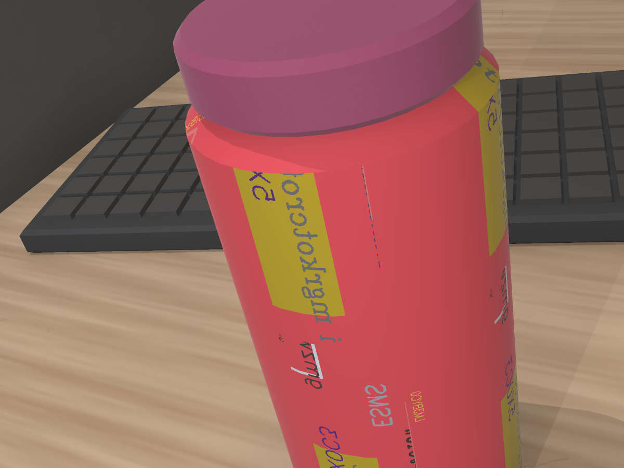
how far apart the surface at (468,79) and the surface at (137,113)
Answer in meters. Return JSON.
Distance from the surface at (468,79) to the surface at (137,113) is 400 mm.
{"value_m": 0.4}
